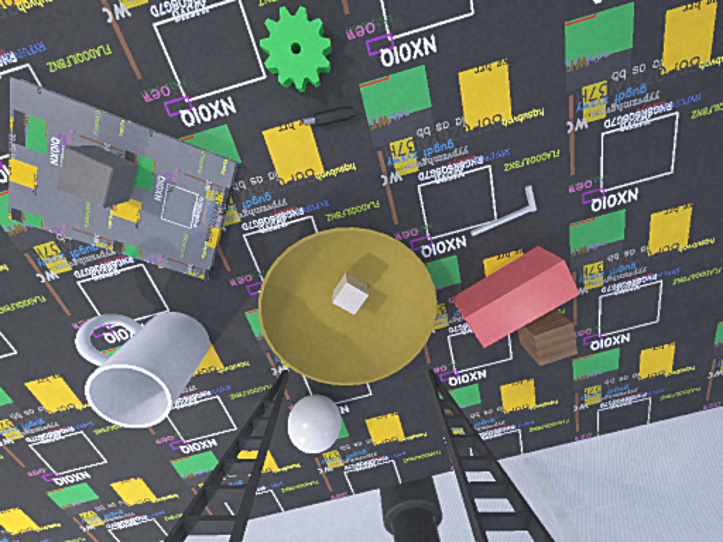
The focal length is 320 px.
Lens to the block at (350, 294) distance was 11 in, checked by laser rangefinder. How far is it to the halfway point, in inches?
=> 5.5
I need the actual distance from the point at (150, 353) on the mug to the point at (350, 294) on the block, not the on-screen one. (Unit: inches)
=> 6.4
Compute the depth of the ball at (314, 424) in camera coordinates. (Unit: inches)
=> 12
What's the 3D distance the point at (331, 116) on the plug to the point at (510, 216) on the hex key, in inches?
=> 6.8
